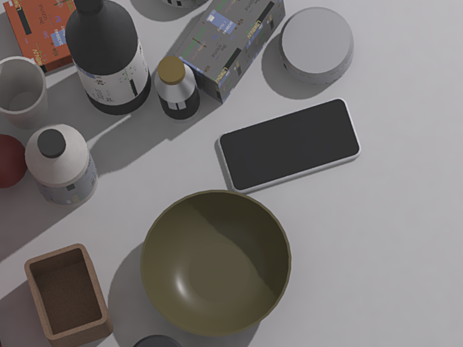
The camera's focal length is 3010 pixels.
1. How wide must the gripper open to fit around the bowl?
0.17 m or so.
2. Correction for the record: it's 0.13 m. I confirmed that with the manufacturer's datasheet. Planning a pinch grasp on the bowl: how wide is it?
From what you told me, 0.13 m.
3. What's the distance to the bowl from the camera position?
Depth: 2.63 m.
